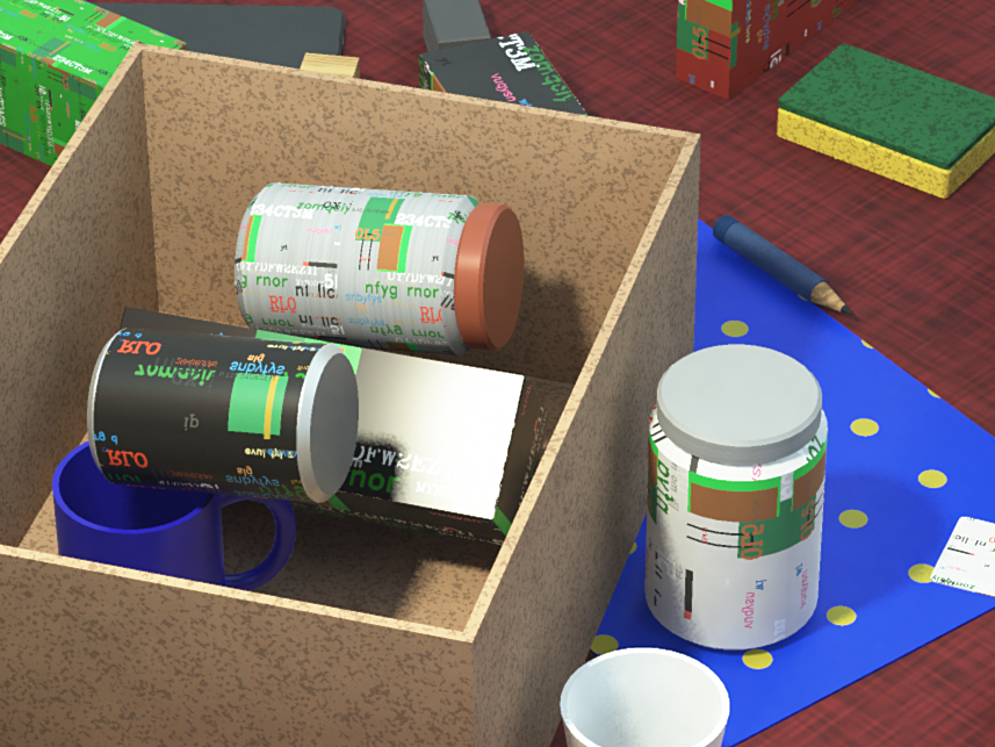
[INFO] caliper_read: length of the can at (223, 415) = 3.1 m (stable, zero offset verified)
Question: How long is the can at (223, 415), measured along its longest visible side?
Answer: It looks closer to 0.13 m, so I'd double-check that 3.1 m.

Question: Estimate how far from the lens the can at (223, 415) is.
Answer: 1.88 m

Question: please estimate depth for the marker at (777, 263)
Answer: 2.23 m

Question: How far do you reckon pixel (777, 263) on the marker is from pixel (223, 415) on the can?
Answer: 0.45 m

